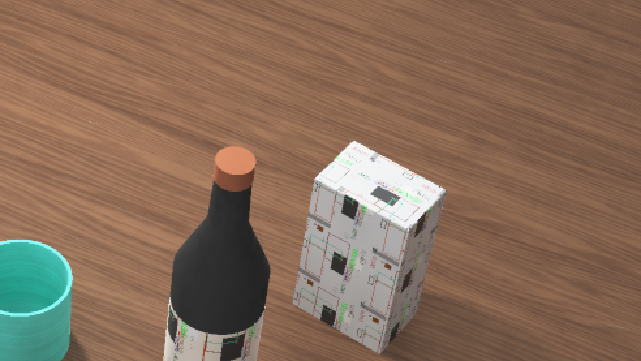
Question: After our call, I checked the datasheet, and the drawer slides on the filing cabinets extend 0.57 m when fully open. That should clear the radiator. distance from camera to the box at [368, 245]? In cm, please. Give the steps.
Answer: Real span ~ 11.1 cm
Endpoints: (305, 232), (428, 262)
Span in pixels = sqrt((428 - 305)**2 + (262 - 232)**2) = 127 px
Focal length ~ 1810 px
Distance from the camera = focal length * real span / span in pixels = 1810 * 11.1 / 127 = 158.2 cm
